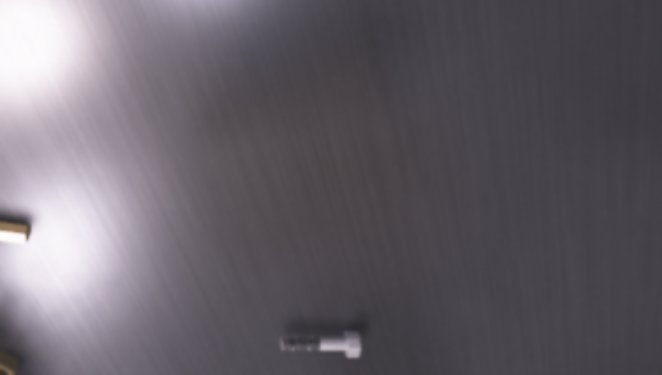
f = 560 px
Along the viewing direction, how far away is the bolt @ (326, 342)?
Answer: 0.178m
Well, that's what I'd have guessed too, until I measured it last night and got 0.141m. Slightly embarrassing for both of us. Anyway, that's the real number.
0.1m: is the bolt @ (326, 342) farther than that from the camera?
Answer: yes
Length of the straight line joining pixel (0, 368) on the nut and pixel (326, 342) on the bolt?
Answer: 0.084m
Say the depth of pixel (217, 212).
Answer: 0.12m
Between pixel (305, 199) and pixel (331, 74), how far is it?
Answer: 0.029m
